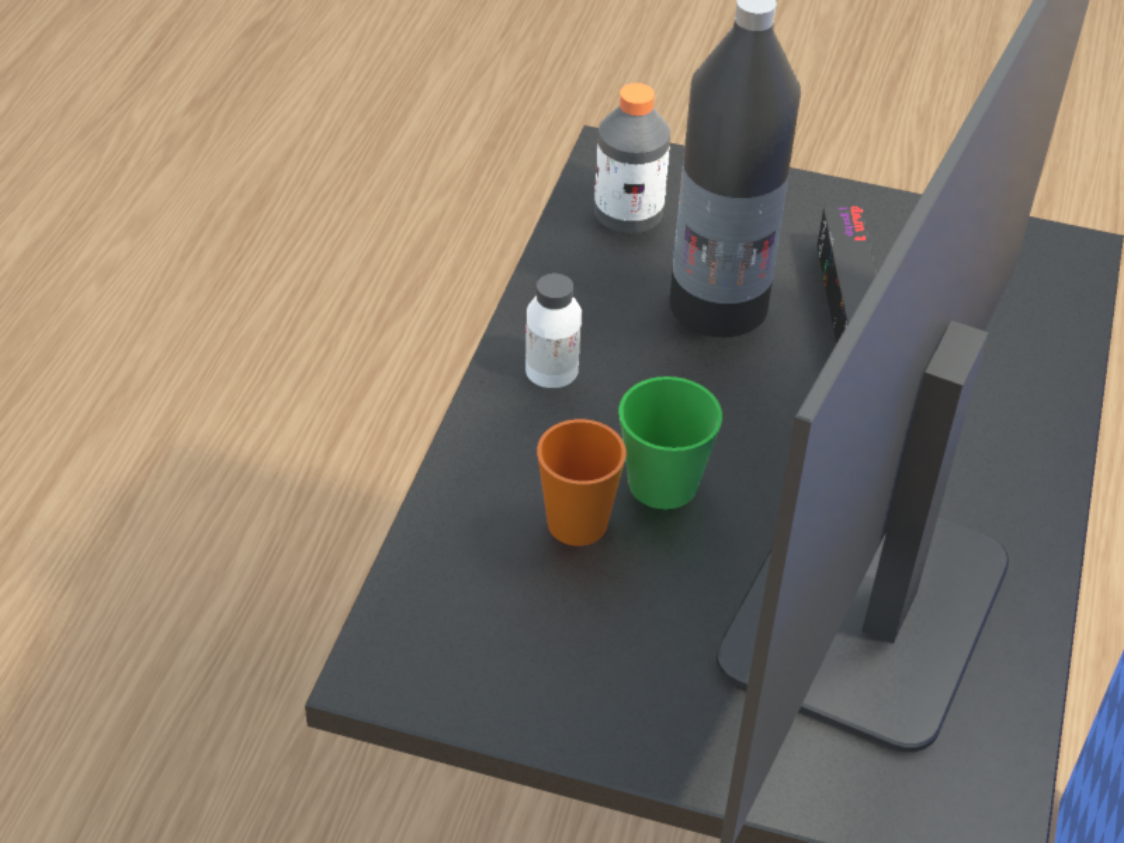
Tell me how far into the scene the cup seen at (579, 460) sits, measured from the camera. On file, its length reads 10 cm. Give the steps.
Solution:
Real size ≈ 10.0 cm, as given
Edge pixels: (559, 540), (589, 420)
Size in pixels = sqrt((589 - 559)^2 + (540 - 420)^2) = 124 px
Focal length ≈ 1820 px
Distance = focal length * real size / size in pixels = 1820 * 10.0 / 124 = 146.8 cm
